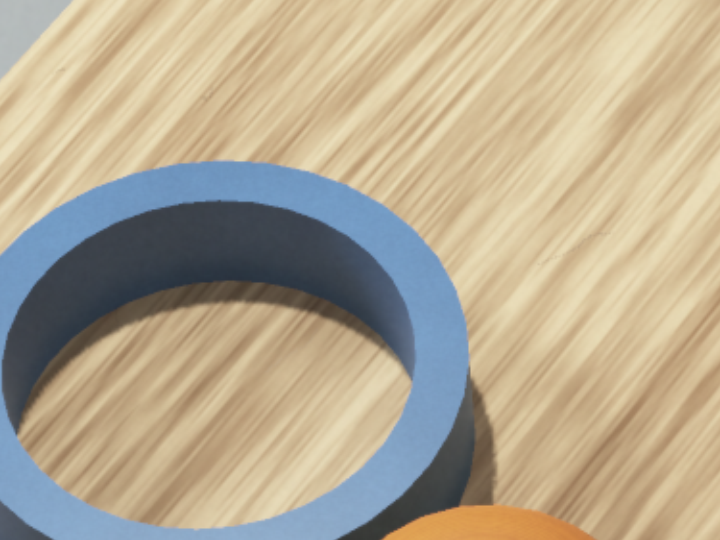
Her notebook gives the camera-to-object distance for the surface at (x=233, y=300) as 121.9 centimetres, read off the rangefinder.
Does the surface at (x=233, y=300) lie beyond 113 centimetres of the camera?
Yes
